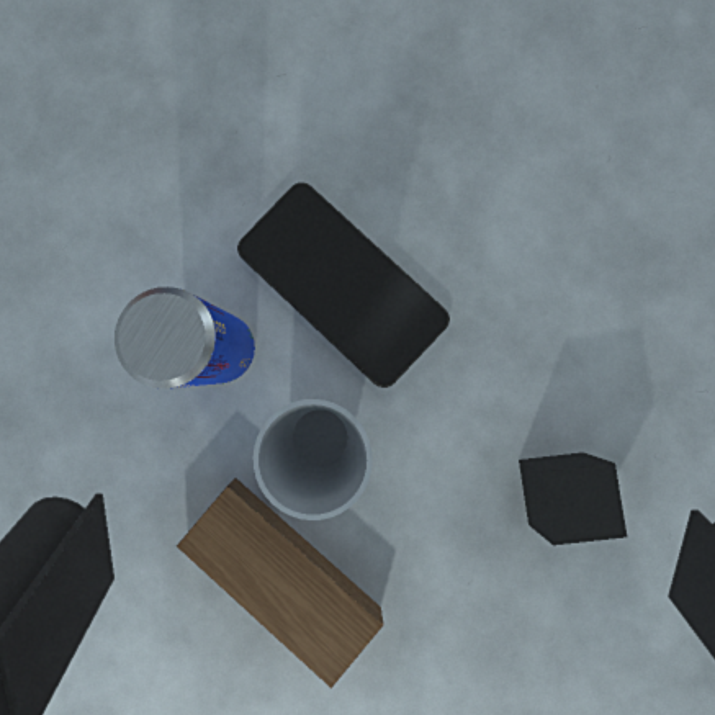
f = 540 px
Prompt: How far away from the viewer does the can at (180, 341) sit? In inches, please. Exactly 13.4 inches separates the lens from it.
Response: 13.4 inches

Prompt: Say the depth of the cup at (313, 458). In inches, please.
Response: approx. 19.9 inches

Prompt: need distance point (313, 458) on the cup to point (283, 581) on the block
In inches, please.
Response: approx. 4.2 inches

